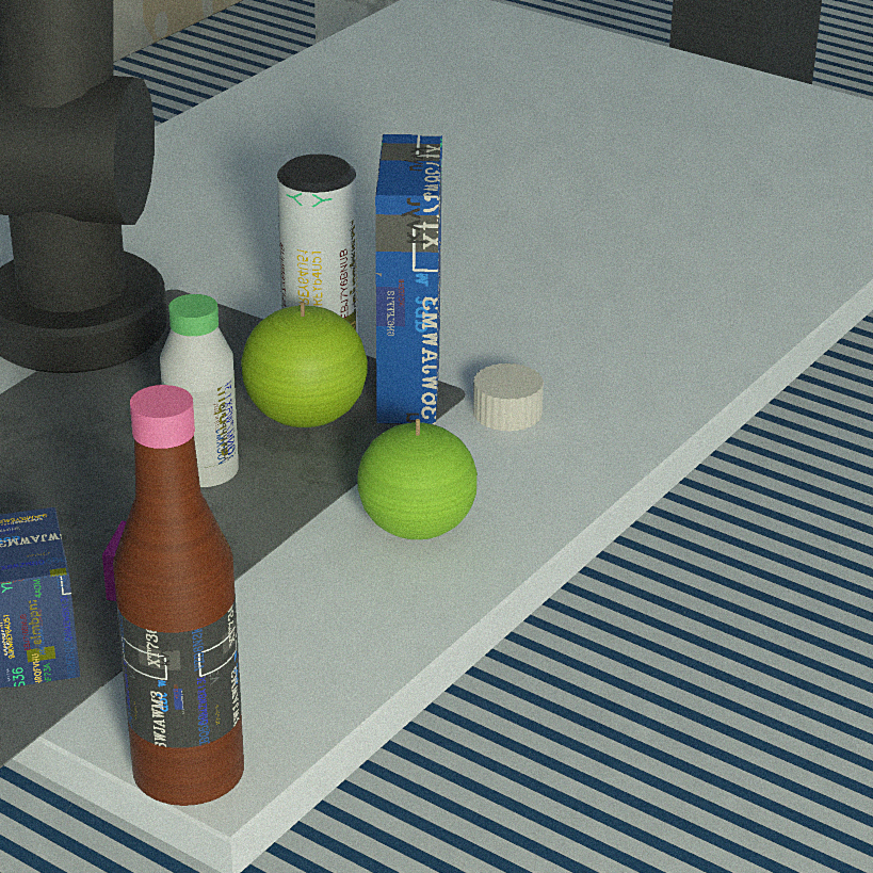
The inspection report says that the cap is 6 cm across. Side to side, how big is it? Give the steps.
Physical size ~ 6.0 cm (given)
No estimate is needed, so the answer is 6.0 cm.
